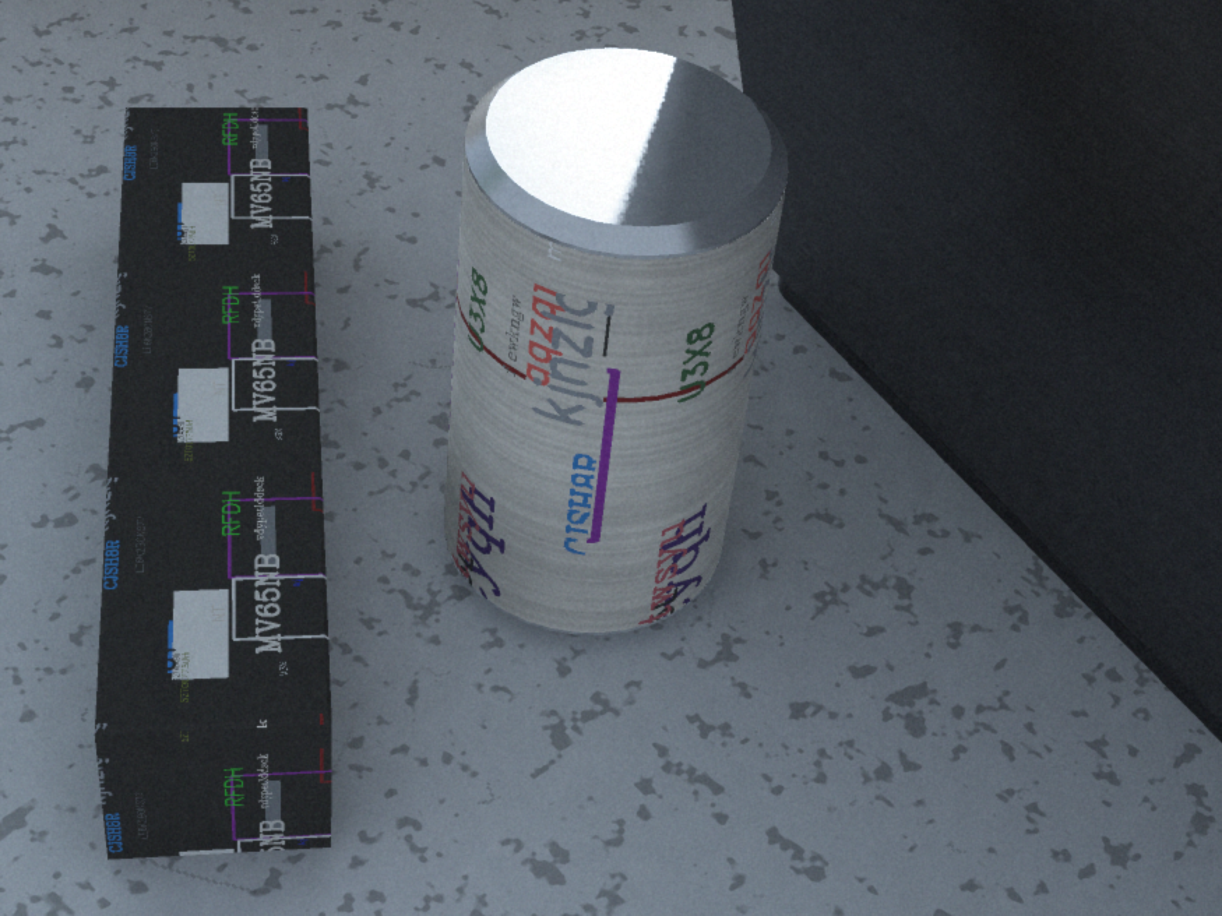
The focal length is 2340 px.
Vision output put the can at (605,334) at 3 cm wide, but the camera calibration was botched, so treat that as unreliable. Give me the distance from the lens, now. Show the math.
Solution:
True size ≈ 6.4 cm
Opposite edges: (456, 317), (753, 366)
Size in the image = sqrt((753 - 456)^2 + (366 - 317)^2) = 301 px
Depth = focal length * true size / size in the image = 2340 * 6.4 / 301 = 49.8 cm
